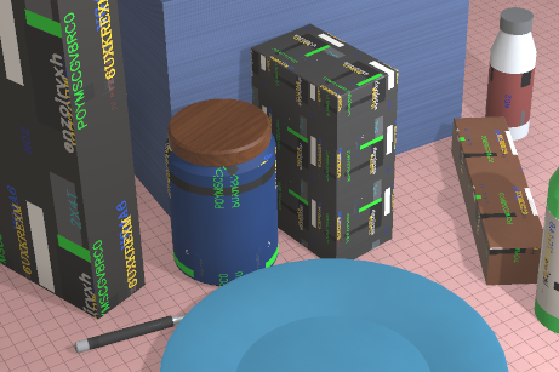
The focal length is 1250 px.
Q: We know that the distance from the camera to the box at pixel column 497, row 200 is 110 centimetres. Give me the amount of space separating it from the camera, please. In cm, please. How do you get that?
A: Depth = 110.0 cm (from the question)
So the depth is 110.0 cm.
